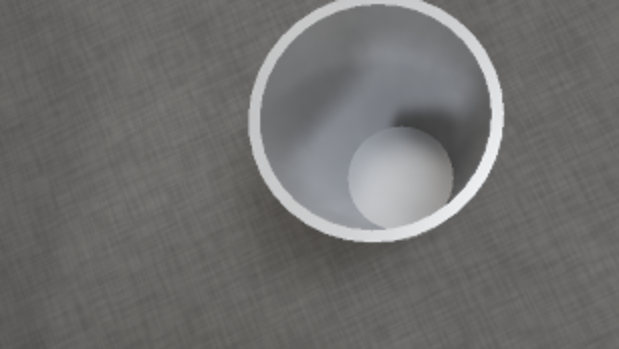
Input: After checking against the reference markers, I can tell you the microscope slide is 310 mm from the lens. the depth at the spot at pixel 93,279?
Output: 311 mm
